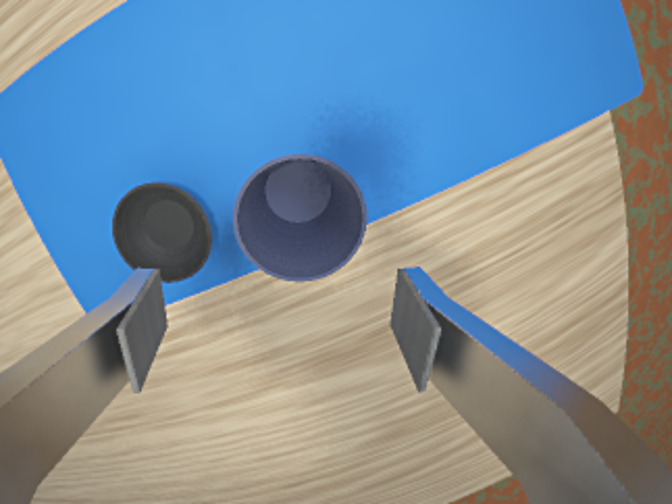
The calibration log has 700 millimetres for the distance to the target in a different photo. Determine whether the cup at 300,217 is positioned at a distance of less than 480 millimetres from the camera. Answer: Yep.
